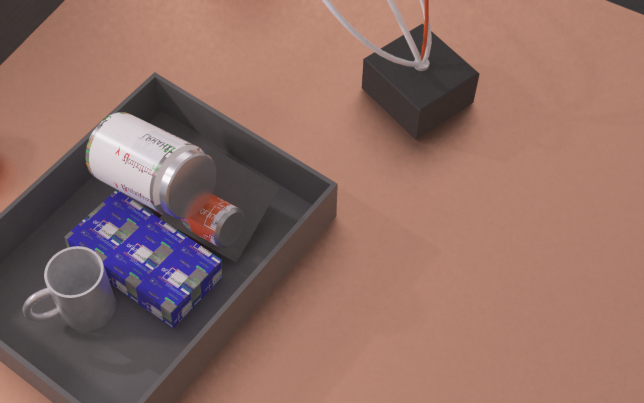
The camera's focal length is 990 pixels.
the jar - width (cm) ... 8.6
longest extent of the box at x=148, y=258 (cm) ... 17.8
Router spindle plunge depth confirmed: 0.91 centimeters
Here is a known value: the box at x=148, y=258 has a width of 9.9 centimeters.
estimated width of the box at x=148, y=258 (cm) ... 9.9
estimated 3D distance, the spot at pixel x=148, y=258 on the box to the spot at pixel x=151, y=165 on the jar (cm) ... 12.3
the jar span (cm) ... 16.1
